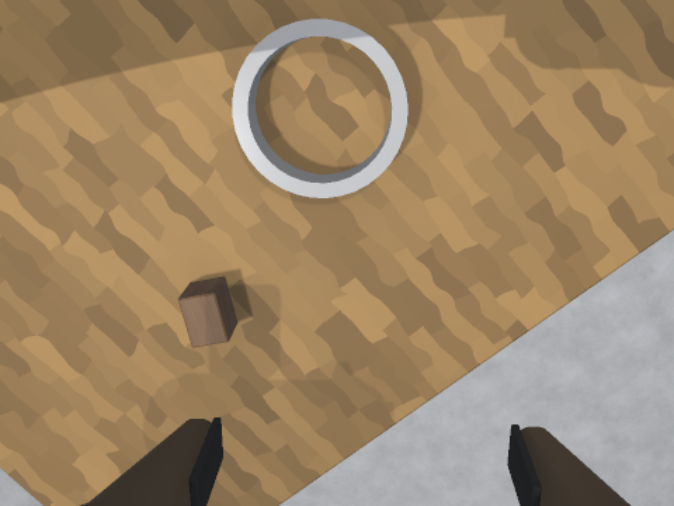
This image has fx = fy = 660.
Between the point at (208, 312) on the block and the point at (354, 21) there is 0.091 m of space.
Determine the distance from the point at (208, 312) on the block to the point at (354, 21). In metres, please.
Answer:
0.091 m.
